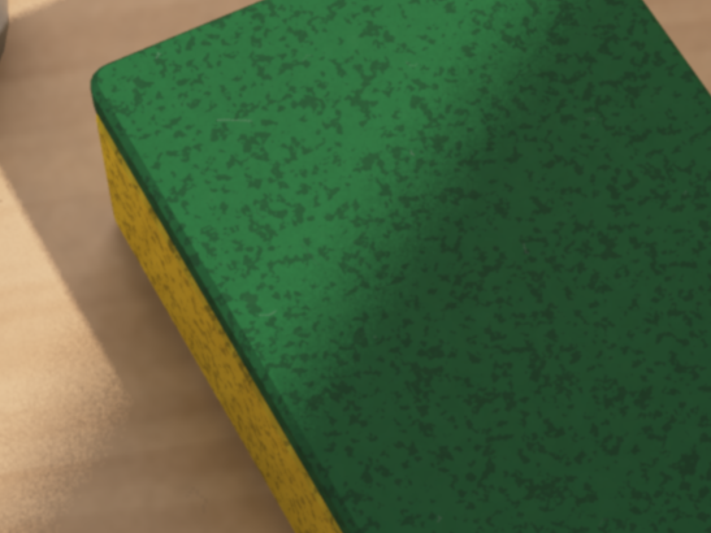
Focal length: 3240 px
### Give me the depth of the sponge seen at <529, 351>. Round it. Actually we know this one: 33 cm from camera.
33 cm

